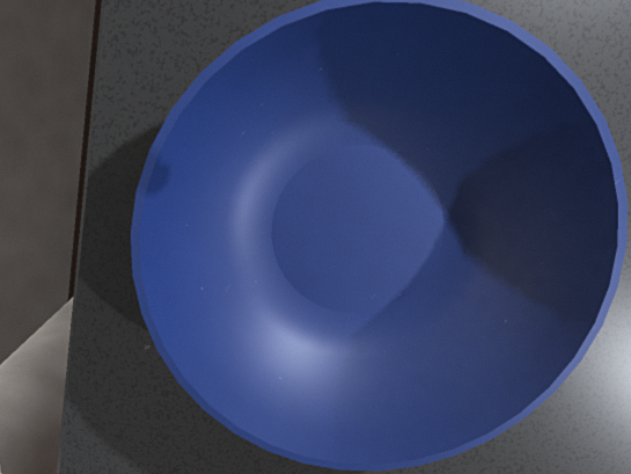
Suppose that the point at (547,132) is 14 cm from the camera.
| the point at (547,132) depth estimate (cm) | 14 |
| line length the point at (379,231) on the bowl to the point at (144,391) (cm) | 10 |
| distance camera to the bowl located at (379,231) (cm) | 16 |
